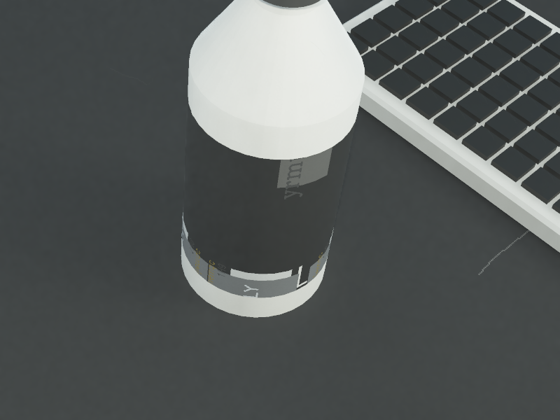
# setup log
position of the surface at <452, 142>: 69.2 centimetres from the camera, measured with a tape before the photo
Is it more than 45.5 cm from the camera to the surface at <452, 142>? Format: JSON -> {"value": true}
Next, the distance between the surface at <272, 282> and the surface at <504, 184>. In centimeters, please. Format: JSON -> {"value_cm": 17.8}
